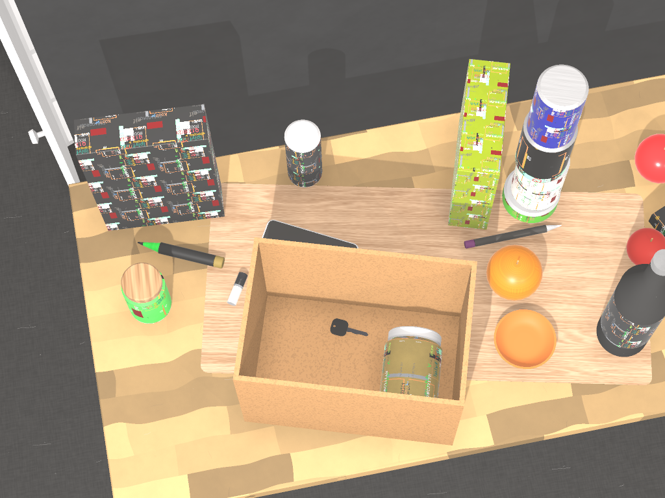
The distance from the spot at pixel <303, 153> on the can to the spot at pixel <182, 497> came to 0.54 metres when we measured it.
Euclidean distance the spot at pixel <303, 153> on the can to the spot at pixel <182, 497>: 0.54 metres
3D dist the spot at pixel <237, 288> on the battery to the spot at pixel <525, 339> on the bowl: 0.45 metres
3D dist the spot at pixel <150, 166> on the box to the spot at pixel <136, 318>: 0.27 metres
